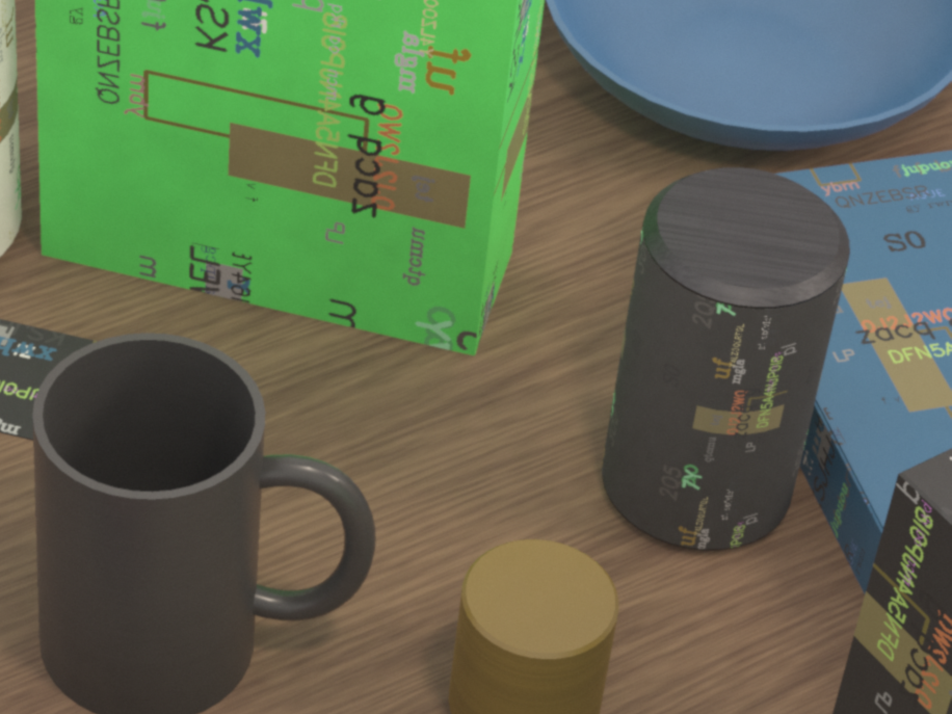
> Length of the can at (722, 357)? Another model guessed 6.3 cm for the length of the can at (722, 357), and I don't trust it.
About 13.3 cm.
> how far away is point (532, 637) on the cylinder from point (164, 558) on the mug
About 11.6 cm.
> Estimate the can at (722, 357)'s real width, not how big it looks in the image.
About 6.5 cm.
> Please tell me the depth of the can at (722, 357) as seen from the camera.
About 90.6 cm.
